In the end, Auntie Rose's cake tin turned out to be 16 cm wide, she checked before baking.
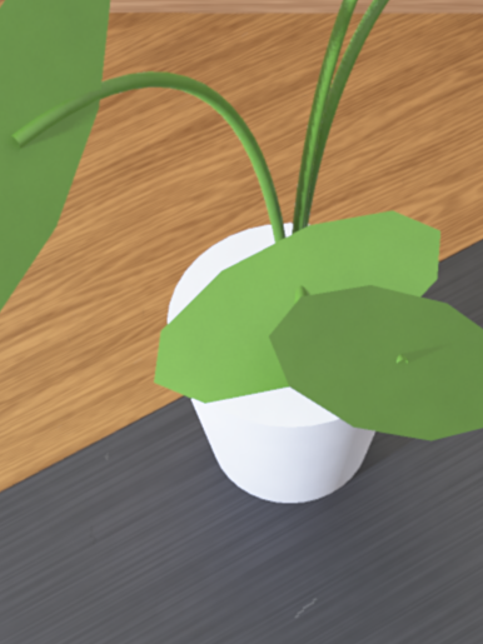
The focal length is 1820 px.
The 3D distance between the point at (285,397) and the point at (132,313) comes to 99.6 cm.
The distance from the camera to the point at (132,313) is 158.8 cm.
